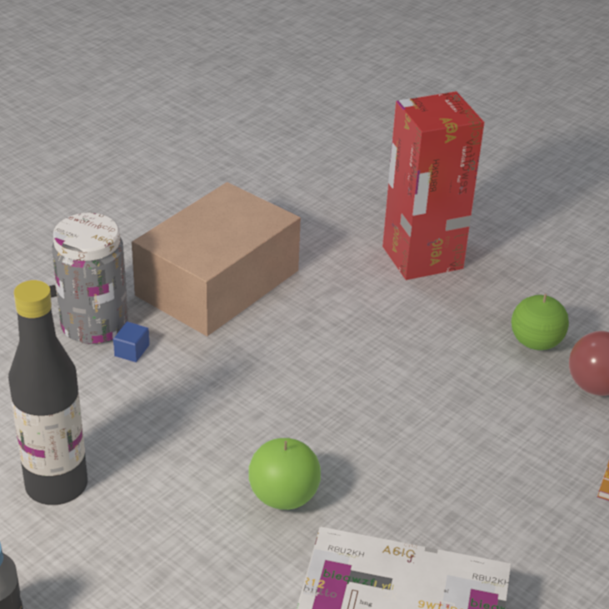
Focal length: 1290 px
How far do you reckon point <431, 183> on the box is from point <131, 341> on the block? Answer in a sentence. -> The direct distance between point <431, 183> on the box and point <131, 341> on the block works out to 369 millimeters.
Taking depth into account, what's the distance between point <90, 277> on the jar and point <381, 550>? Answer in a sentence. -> The distance from point <90, 277> on the jar to point <381, 550> is 422 millimeters.
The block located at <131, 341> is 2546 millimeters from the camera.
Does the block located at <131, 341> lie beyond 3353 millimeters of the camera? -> nope
